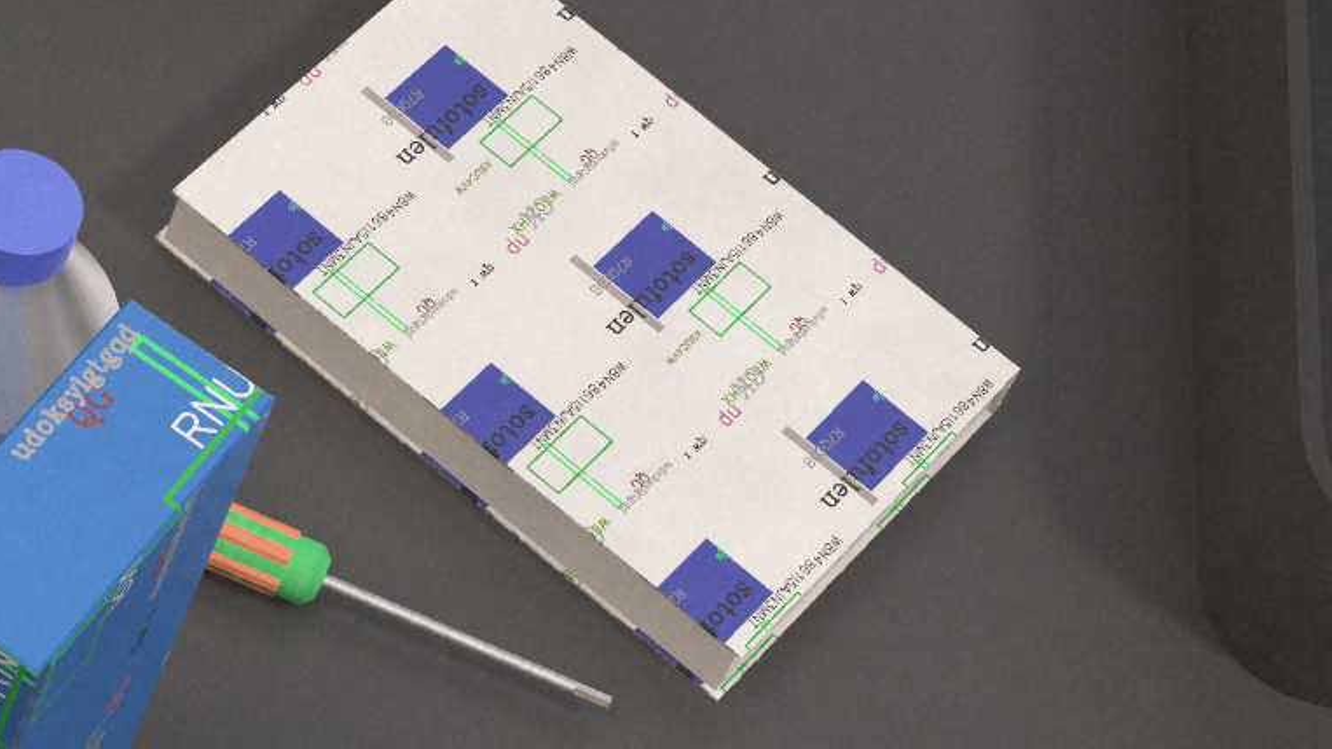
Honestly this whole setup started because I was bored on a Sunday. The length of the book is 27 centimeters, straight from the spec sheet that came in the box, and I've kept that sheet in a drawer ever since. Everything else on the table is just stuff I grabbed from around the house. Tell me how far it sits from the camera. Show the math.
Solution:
True span = 27.0 cm, as given
Edge pixels: (308, 74), (872, 538)
Span in pixels = √((872 − 308)² + (538 − 74)²) = 730 px
Focal length ≈ 5660 px
Distance from the camera = focal length × true span / span in pixels = 5660 × 27.0 / 730 = 209.3 cm
